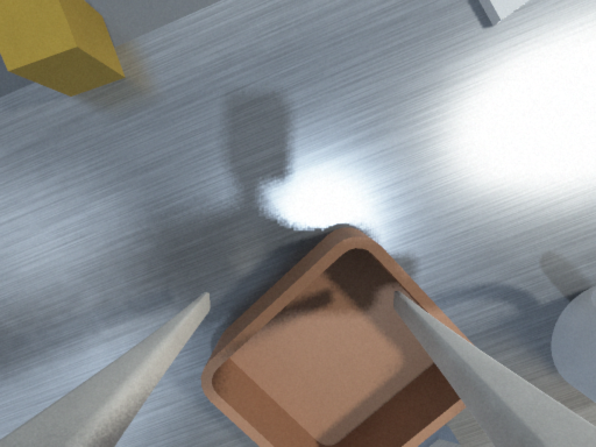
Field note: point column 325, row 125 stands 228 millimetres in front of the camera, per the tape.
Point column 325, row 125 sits 228 millimetres from the camera.
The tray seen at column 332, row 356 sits 250 millimetres from the camera.
